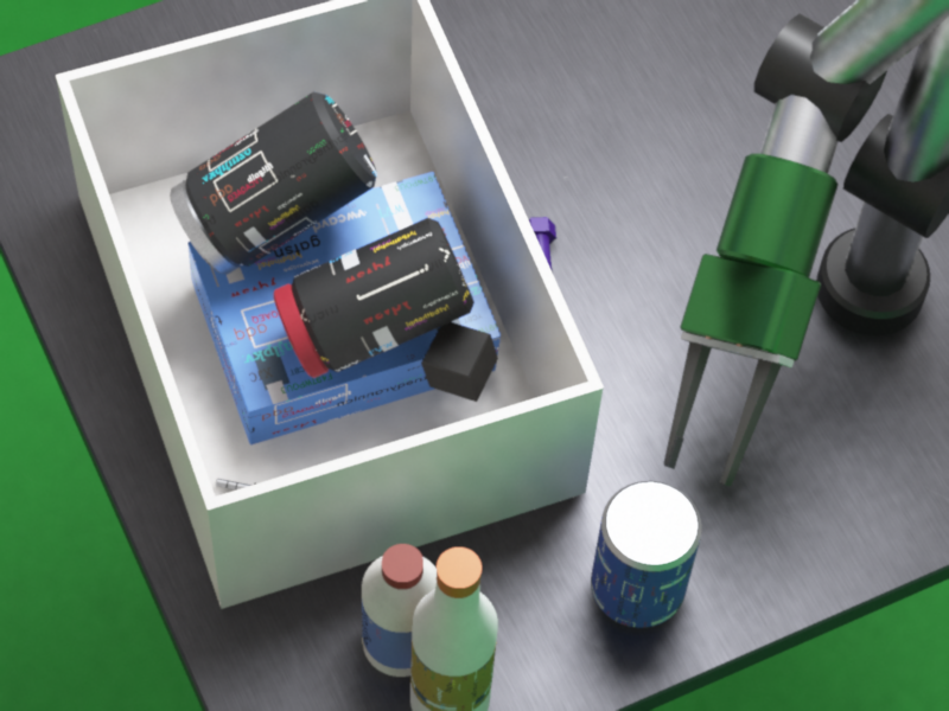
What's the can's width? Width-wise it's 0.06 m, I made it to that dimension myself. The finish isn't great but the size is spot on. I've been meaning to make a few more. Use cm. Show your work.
Actual size ≈ 6.0 cm (from the question)
So the width is 6.0 cm.
